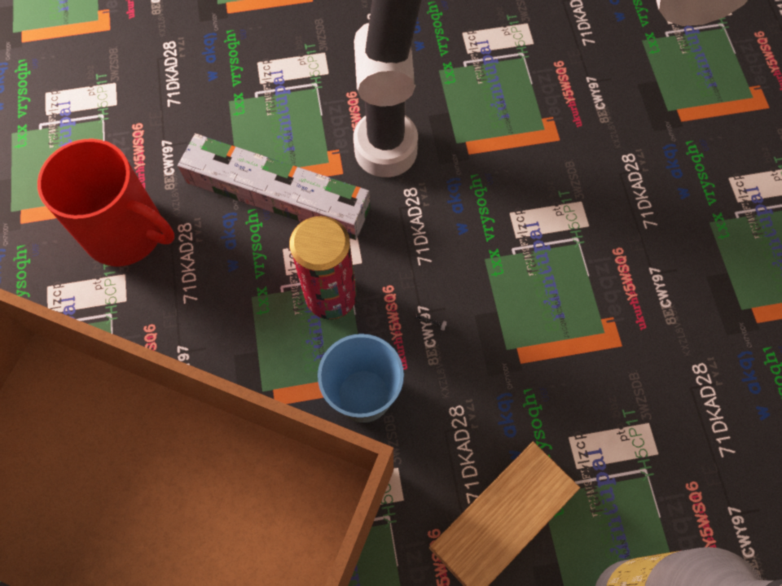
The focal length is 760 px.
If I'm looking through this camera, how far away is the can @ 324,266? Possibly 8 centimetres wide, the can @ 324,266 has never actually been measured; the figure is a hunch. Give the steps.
Actual size ≈ 4.9 cm
Edge pixels: (298, 274), (352, 261)
Size in pixels = √((352 - 298)² + (274 - 261)²) = 56 px
Depth = focal length × actual size / size in pixels = 760 × 4.9 / 56 = 66.5 cm
